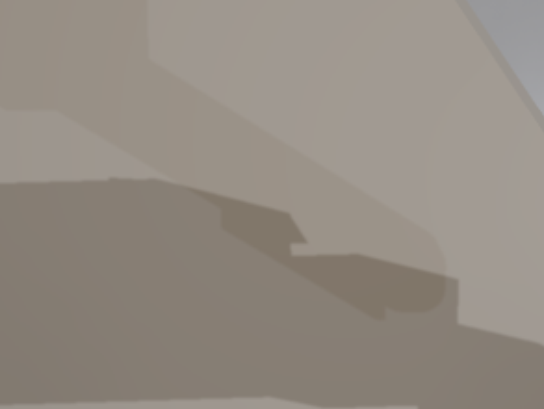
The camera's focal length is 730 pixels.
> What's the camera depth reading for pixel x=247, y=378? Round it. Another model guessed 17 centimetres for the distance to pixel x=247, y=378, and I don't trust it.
About 13 centimetres
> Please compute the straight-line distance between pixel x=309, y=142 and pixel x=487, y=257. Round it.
About 4 centimetres
